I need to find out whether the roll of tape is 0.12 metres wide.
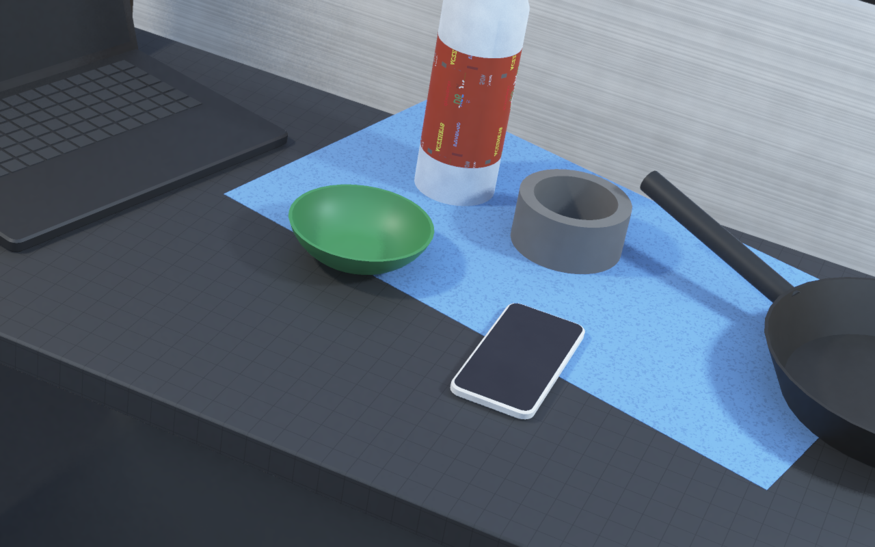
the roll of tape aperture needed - 0.1 metres.
